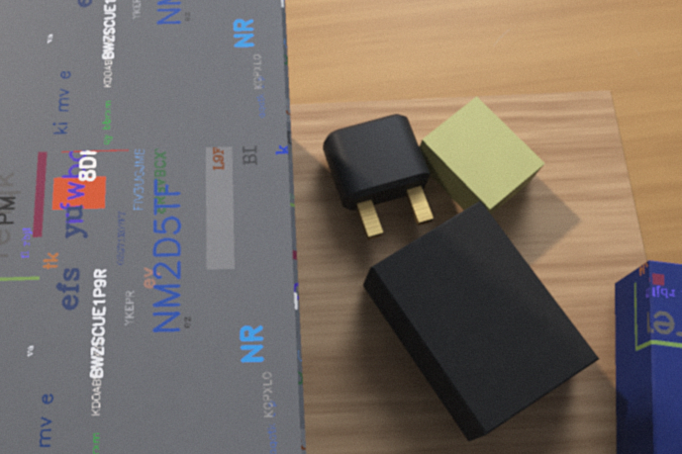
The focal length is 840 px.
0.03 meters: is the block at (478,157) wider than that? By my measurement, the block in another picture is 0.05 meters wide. Yep.
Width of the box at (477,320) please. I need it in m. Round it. 0.06 meters.
